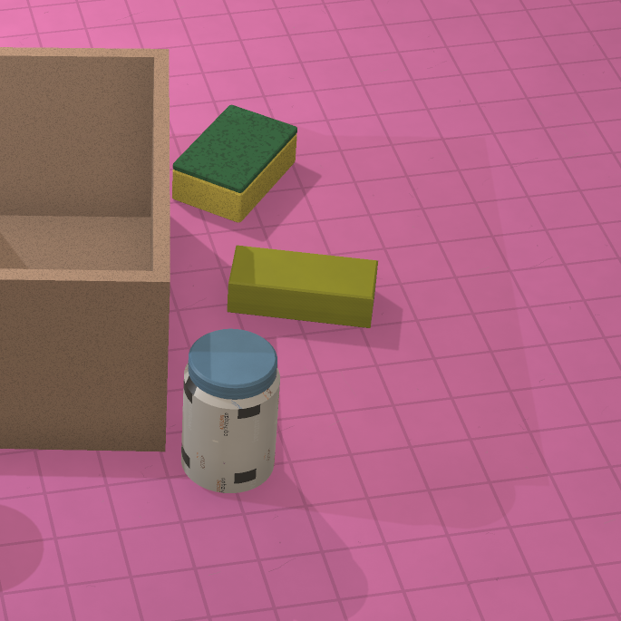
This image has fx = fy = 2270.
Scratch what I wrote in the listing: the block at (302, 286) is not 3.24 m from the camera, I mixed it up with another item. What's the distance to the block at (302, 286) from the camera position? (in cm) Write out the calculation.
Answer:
True size ≈ 5.6 cm
Edge pixels: (298, 319), (305, 253)
Apparent size = √((305 − 298)² + (319 − 253)²) = 66 px
Depth = focal length × true size ÷ apparent size = 2270 × 5.6 ÷ 66 = 192.6 cm
